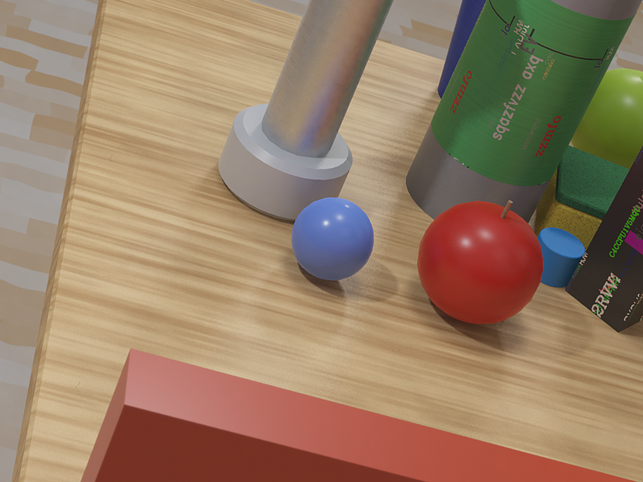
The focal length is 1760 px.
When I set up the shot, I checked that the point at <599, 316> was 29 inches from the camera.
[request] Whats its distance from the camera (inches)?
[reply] 29
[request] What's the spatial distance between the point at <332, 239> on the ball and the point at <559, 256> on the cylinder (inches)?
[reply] 4.6
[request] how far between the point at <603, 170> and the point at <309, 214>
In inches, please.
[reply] 6.8
